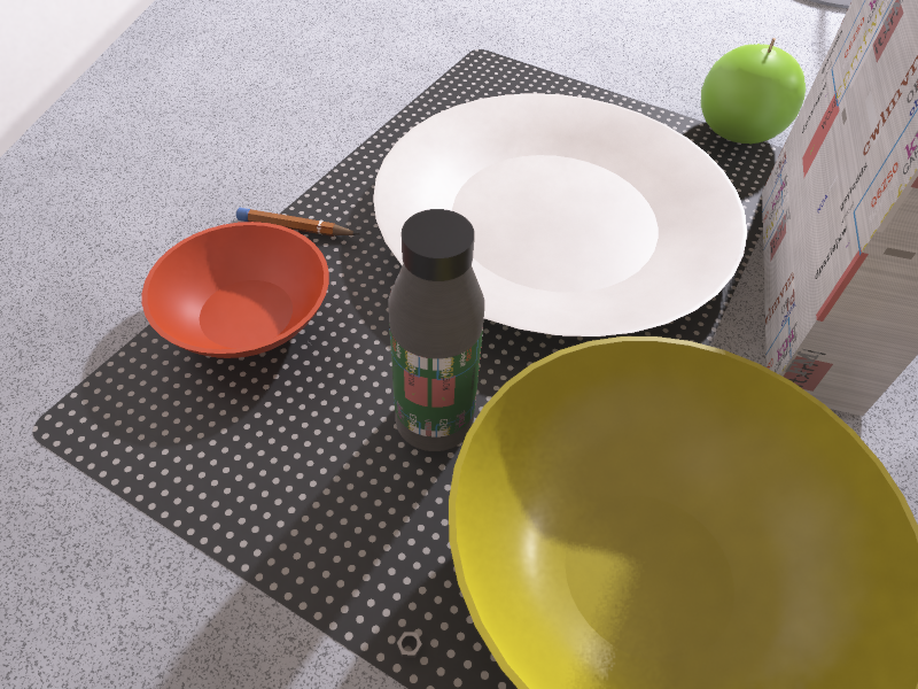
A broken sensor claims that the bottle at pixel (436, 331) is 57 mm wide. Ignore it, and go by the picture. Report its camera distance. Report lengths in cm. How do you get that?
True size ≈ 4.1 cm
Endpoints: (390, 330), (482, 330)
Size in pixels = 482 - 390 = 92 px
Focal length ≈ 690 px
Depth = focal length * true size / size in pixels = 690 * 4.1 / 92 = 30.7 cm
